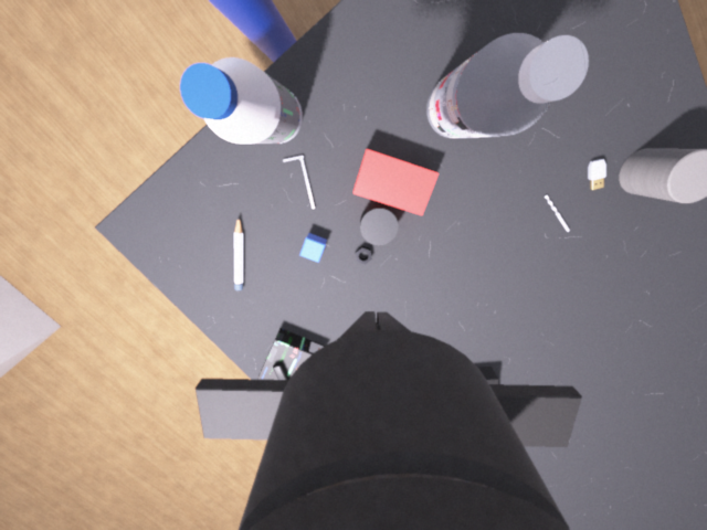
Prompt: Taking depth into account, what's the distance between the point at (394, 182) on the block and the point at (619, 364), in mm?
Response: about 424 mm

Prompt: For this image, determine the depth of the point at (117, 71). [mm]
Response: about 1028 mm

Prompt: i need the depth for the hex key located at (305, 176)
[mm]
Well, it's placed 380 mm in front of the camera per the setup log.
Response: 380 mm

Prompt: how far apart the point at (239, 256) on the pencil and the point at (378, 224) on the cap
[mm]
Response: about 180 mm

